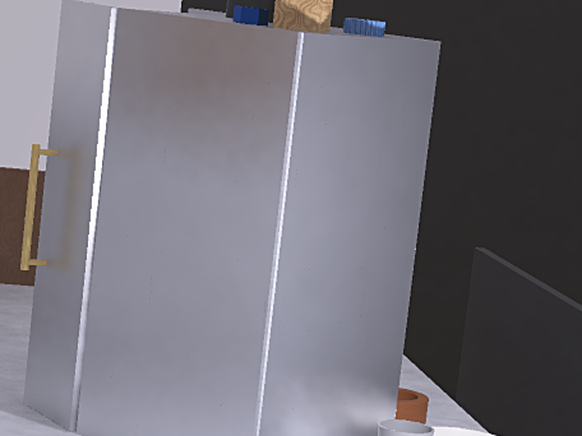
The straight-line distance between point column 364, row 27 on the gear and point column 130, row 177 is 0.35 meters.
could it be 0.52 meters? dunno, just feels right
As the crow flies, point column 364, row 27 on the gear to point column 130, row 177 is 0.35 meters.
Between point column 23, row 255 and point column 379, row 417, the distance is 0.52 meters.
